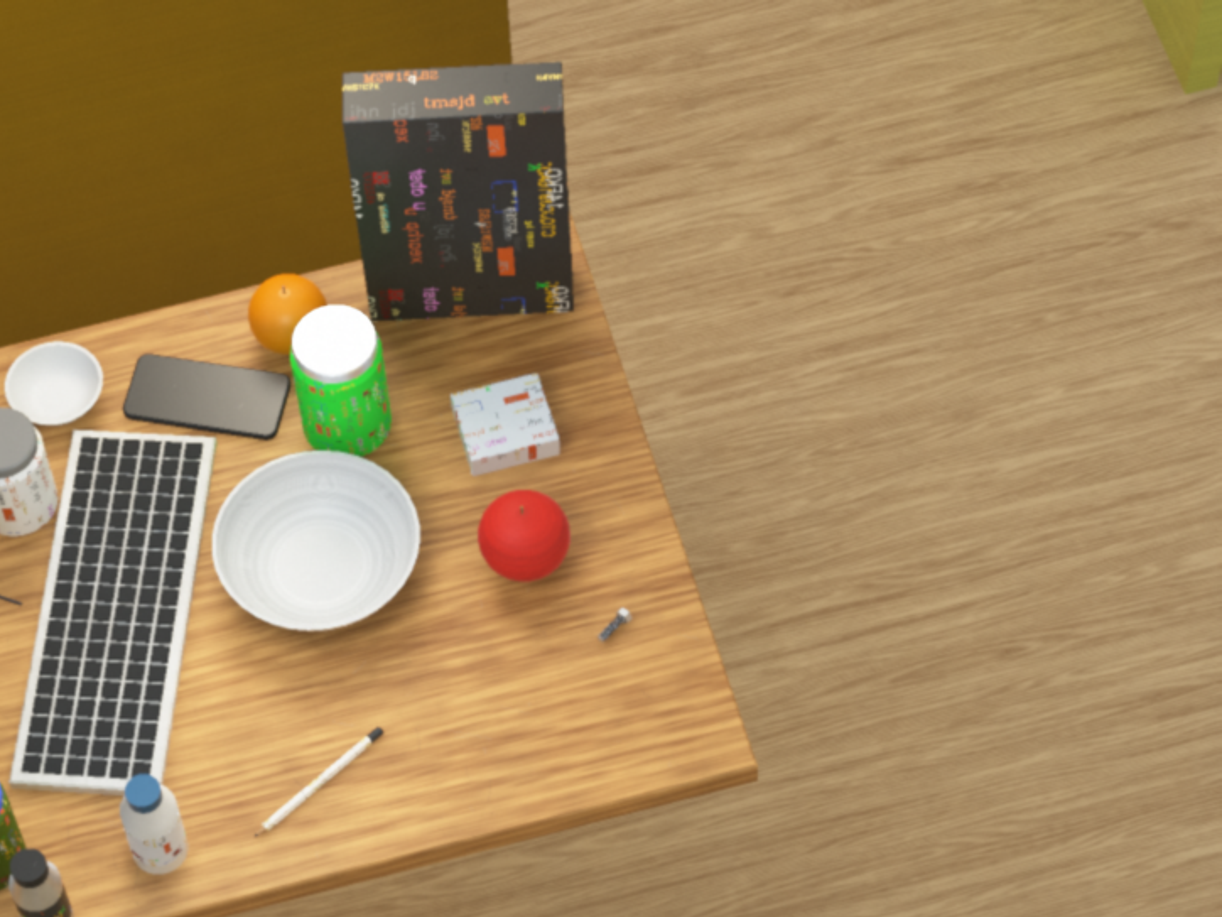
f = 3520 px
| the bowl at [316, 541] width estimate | 0.18 metres |
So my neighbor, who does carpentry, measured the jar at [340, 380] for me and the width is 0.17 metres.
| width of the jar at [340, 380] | 0.17 metres |
